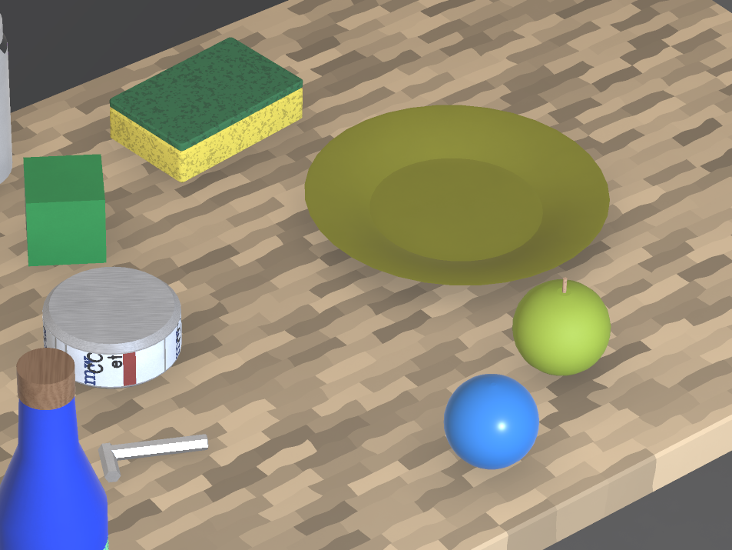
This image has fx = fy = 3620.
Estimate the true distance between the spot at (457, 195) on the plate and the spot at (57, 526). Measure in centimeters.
56
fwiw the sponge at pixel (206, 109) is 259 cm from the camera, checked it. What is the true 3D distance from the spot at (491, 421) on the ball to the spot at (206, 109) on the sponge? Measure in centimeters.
41
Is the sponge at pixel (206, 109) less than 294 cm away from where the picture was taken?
Yes
